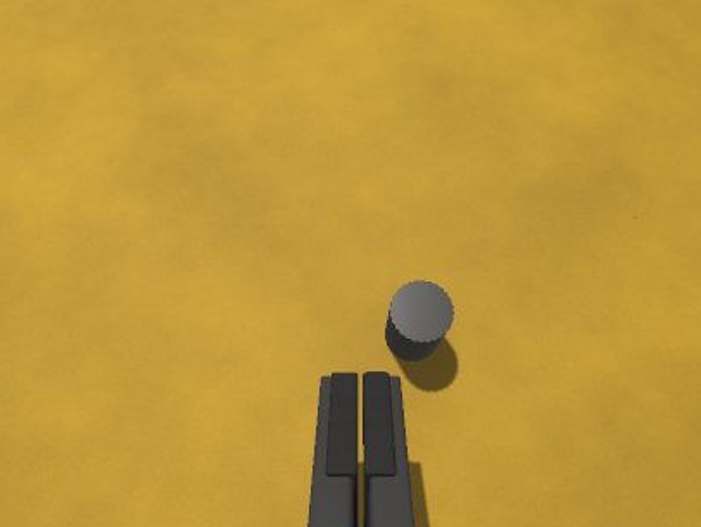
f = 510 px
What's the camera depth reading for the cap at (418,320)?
Close to 14.7 cm.
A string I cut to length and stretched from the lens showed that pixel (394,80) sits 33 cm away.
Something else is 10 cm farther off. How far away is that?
That comes to 43 cm.
